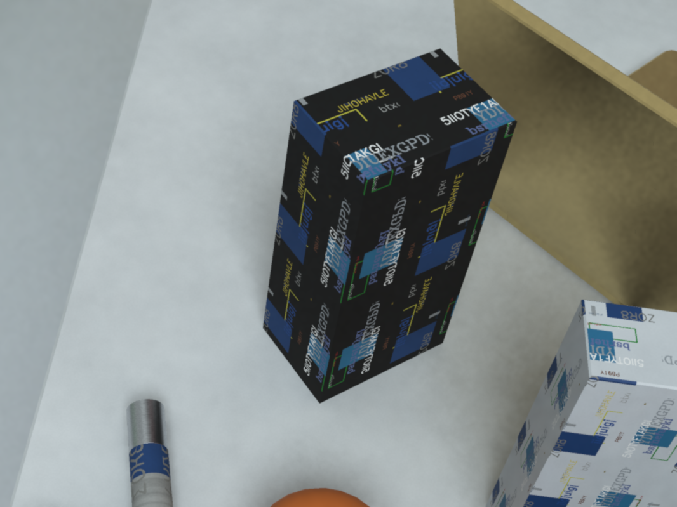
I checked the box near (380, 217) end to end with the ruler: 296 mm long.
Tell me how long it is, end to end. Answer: 296 mm
